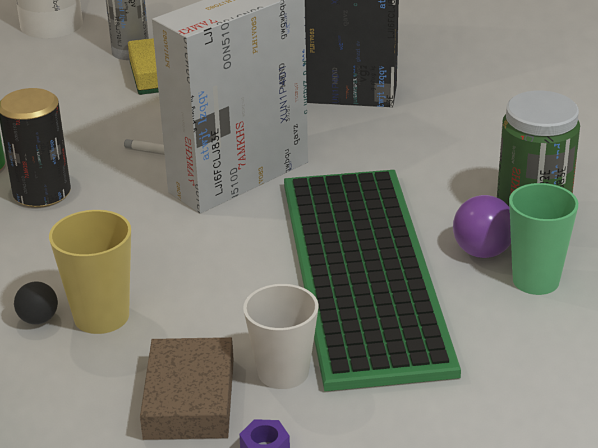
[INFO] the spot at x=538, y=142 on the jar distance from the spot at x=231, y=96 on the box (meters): 0.34
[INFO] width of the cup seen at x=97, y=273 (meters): 0.07
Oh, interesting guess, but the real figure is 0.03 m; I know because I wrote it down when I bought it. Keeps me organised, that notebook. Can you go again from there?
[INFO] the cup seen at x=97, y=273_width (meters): 0.03
